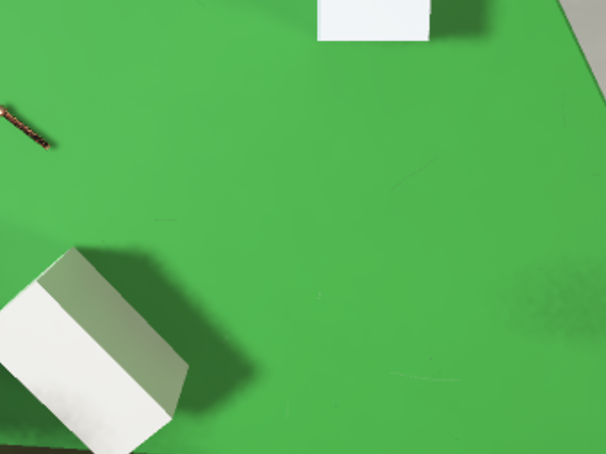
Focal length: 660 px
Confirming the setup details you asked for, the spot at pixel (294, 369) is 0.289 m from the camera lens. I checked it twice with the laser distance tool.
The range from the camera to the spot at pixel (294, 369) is 0.289 m.
